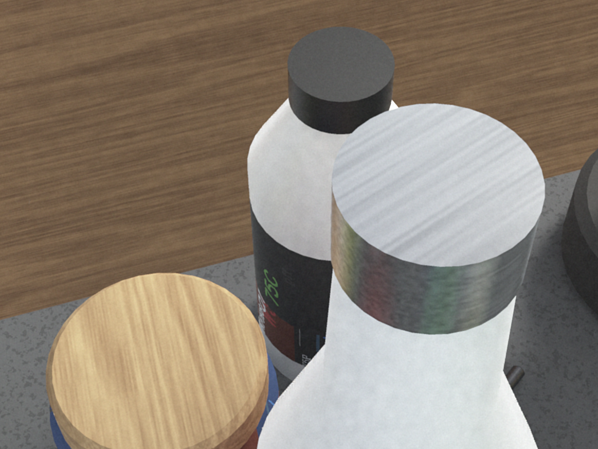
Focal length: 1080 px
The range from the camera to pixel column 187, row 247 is 37.4 inches.
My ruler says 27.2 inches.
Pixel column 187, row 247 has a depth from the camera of 27.2 inches.
